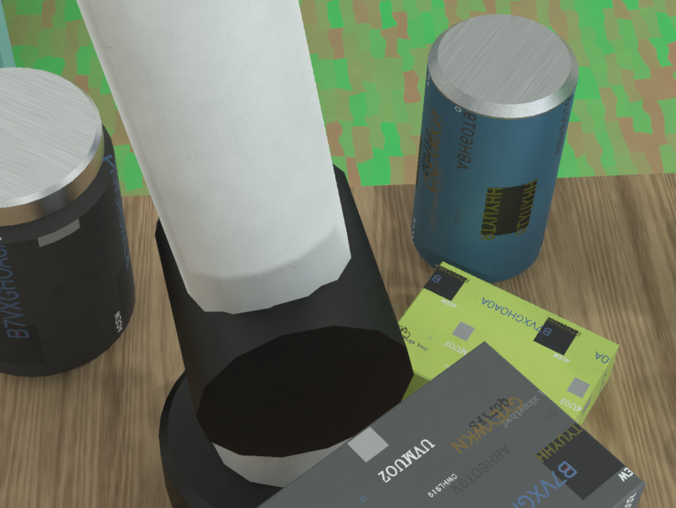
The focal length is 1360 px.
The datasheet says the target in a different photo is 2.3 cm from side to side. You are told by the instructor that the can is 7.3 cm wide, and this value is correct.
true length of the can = 14.1 cm
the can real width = 7.3 cm
